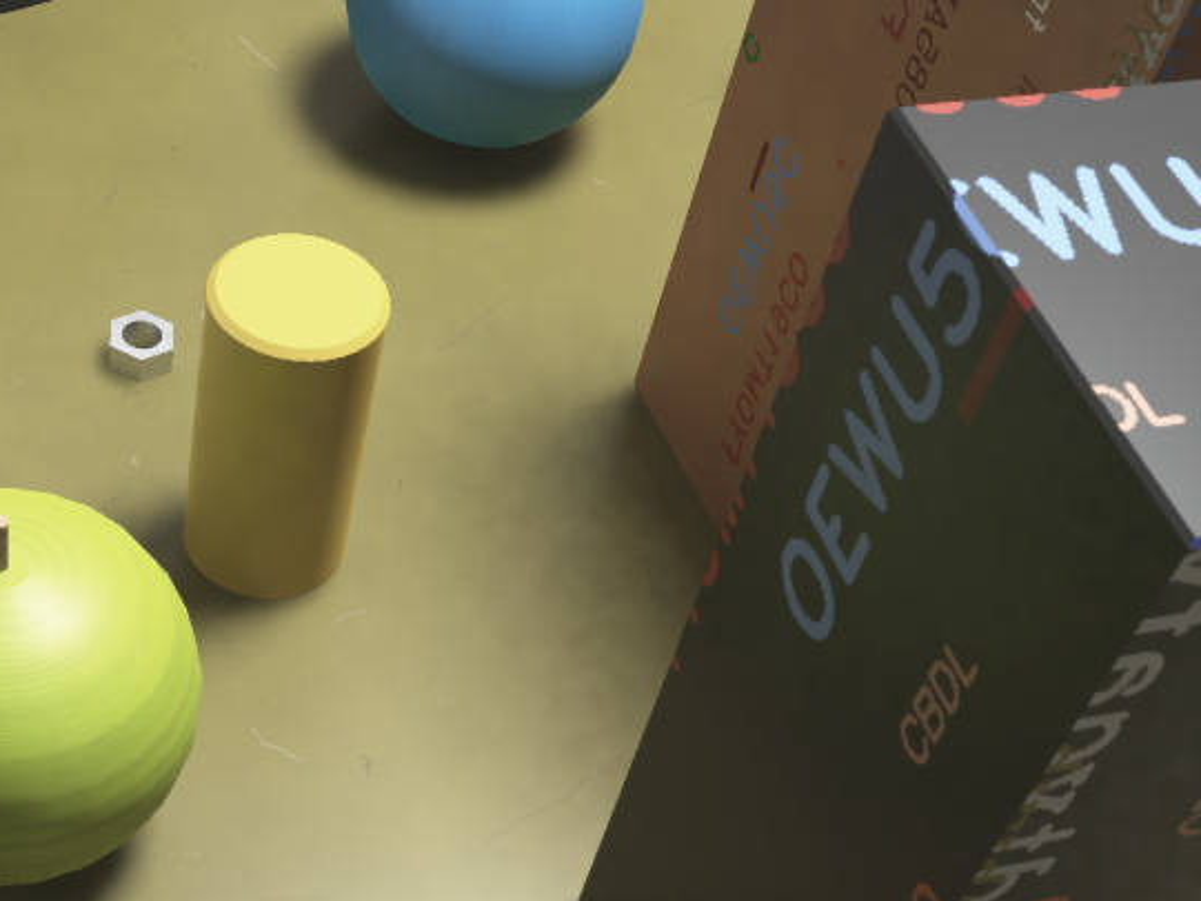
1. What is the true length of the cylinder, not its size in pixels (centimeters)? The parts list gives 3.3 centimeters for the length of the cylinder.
3.3 centimeters
